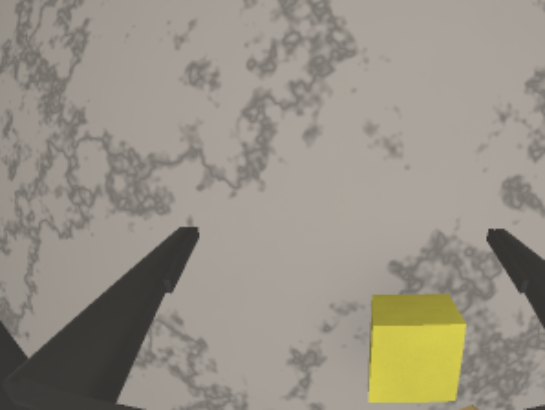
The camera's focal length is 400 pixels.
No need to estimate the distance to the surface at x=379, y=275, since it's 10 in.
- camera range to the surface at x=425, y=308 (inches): 8.8
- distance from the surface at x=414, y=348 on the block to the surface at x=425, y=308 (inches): 1.2
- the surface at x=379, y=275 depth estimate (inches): 10
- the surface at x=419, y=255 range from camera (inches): 9.7
